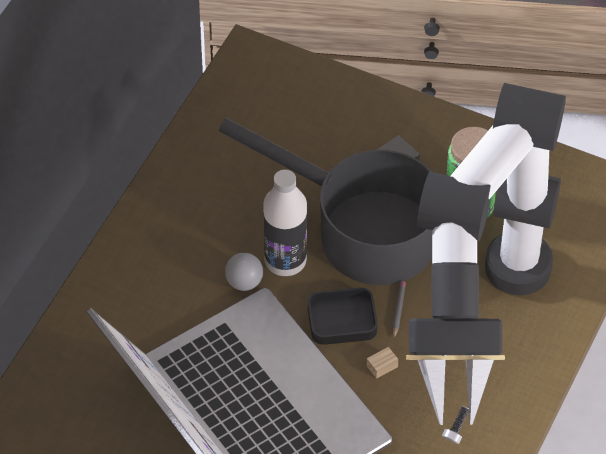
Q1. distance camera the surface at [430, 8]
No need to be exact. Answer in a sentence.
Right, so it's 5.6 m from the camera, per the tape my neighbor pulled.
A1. The answer is 5.6 m.

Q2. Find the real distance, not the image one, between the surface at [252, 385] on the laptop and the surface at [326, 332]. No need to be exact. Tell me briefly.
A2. 0.2 m

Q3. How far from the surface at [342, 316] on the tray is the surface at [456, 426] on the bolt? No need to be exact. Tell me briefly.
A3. Straight line: 0.6 m.

